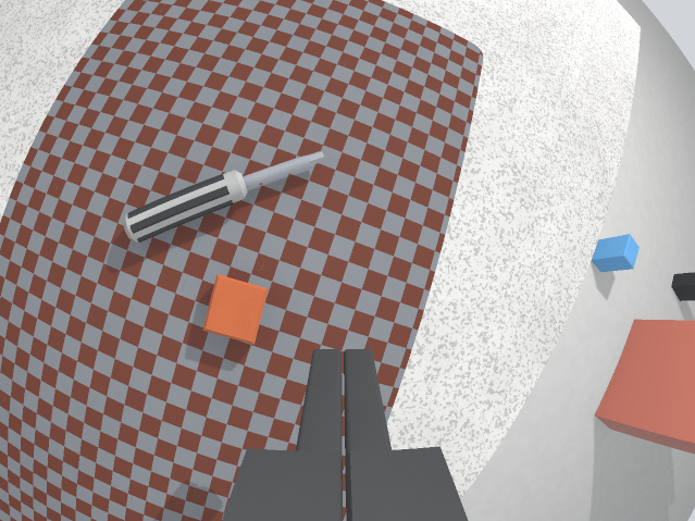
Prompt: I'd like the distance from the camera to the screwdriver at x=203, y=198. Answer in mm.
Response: ~181 mm

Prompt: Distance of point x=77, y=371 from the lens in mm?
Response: ~171 mm

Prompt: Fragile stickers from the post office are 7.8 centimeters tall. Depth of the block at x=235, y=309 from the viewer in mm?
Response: ~183 mm

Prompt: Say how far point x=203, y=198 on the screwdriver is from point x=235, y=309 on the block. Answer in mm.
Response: ~63 mm

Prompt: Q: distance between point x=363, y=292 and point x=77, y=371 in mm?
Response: ~191 mm

